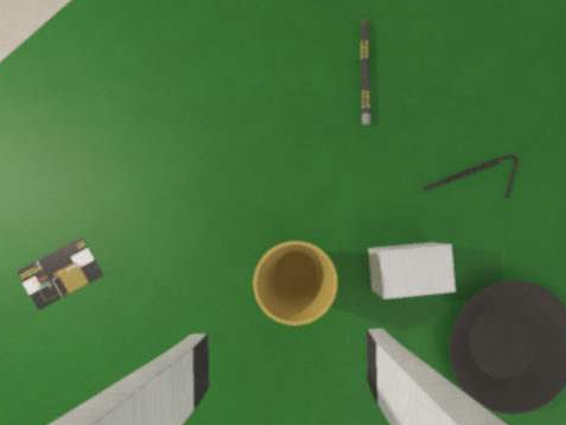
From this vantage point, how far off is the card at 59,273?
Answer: approximately 40cm
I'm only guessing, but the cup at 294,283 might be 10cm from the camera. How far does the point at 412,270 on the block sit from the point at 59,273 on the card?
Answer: approximately 42cm
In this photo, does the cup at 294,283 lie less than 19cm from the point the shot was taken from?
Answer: no
